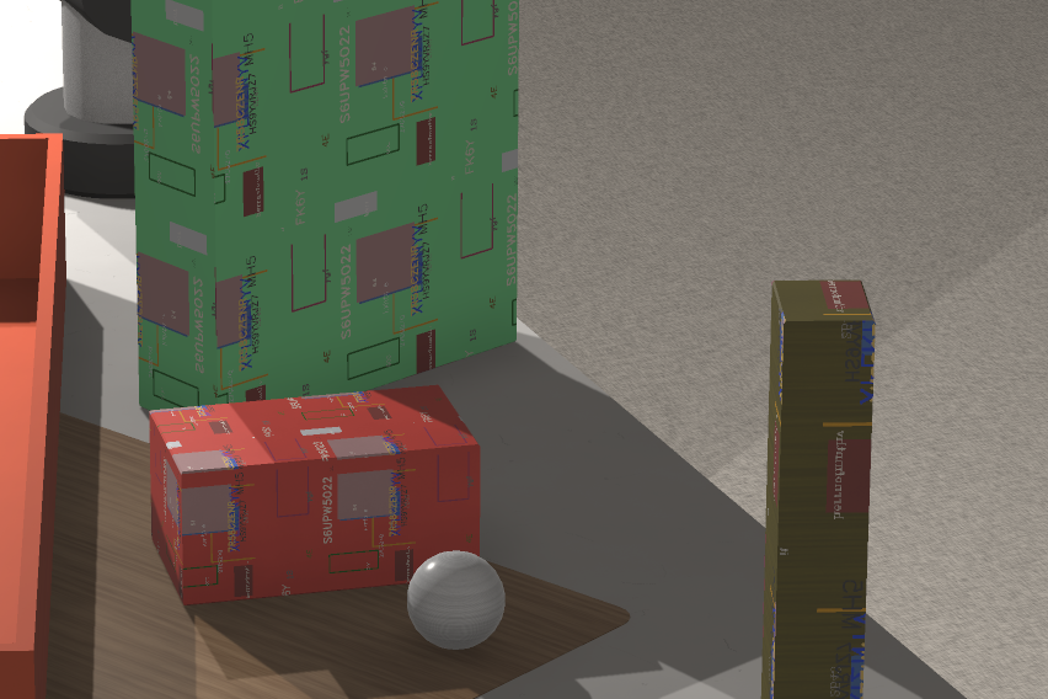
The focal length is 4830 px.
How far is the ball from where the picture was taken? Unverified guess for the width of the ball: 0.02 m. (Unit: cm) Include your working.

Physical size ≈ 3.9 cm
Edges: (407, 600), (503, 600)
Size in pixels = 503 - 407 = 96 px
Depth = focal length · physical size / size in pixels = 4830 · 3.9 / 96 = 196.2 cm
